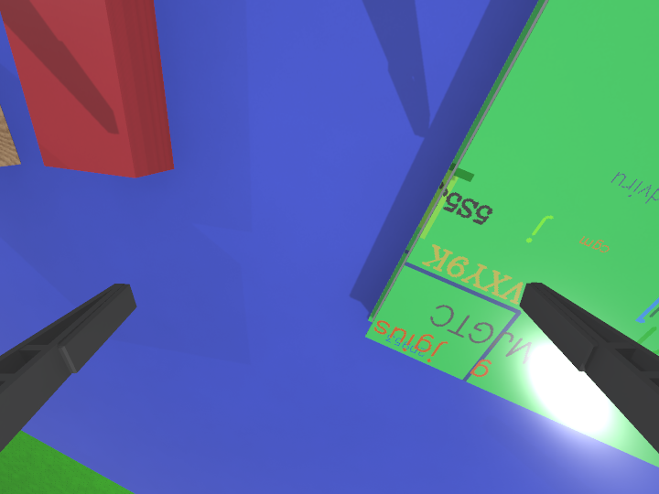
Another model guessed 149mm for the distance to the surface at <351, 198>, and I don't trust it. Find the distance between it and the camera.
124mm
